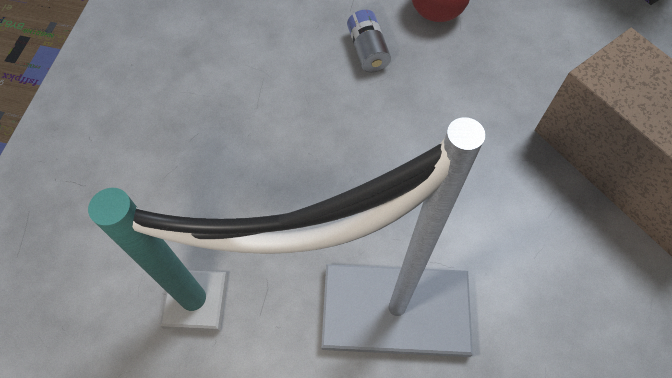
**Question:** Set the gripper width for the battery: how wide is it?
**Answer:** It's about 32 millimeters across.

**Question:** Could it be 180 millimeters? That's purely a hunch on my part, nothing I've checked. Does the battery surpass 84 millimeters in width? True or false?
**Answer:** false

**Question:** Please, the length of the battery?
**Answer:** I make the battery about 68 millimeters.

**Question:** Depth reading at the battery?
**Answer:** 587 millimeters or so.

